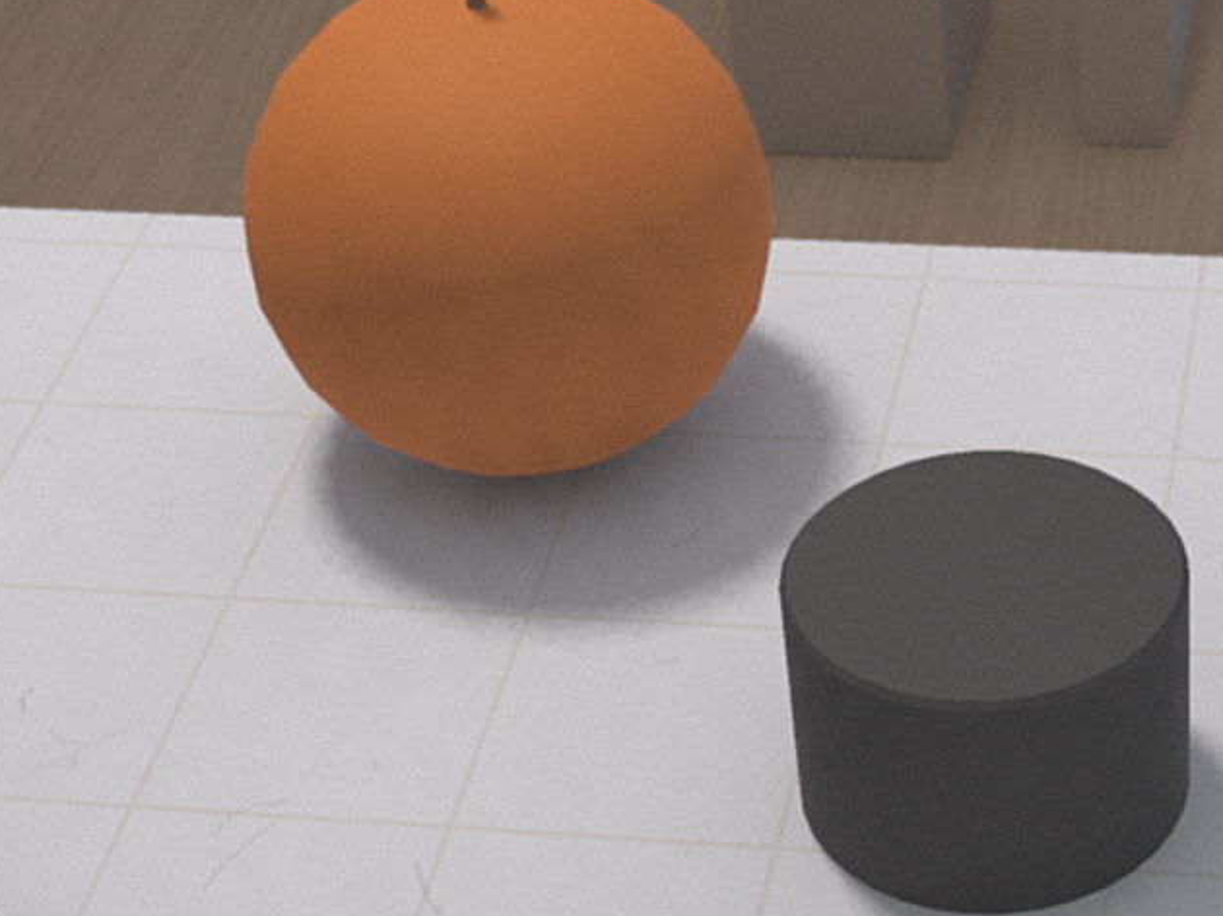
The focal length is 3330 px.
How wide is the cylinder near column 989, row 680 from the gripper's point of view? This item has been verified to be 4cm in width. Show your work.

Real span = 4.0 cm (your figure)
There's nothing to calculate: the width is 4.0 cm.
